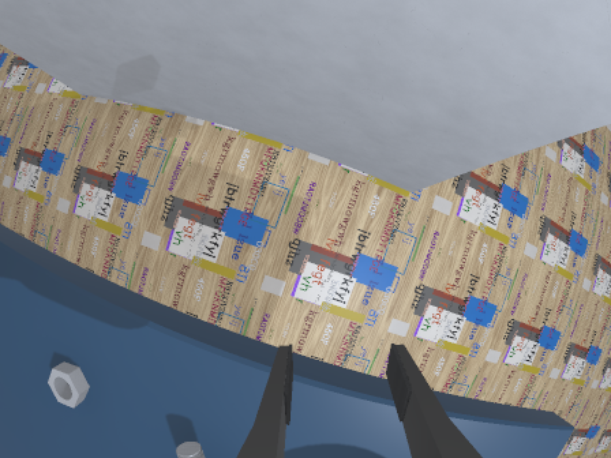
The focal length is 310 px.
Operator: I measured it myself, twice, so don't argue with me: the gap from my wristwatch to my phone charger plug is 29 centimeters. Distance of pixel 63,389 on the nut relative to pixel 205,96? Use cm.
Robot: 57.6
